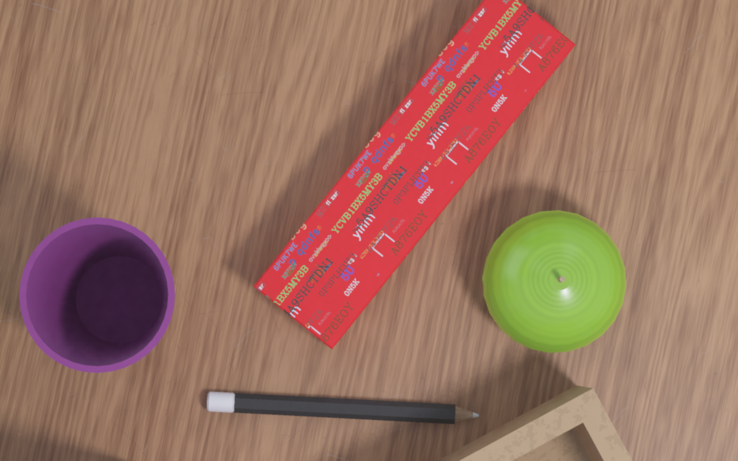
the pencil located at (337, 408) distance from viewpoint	107.6 centimetres.
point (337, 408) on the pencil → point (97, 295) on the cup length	13 centimetres.
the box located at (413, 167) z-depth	105.7 centimetres.
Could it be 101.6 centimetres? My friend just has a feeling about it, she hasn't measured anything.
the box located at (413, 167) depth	105.7 centimetres.
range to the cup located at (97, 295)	108.3 centimetres.
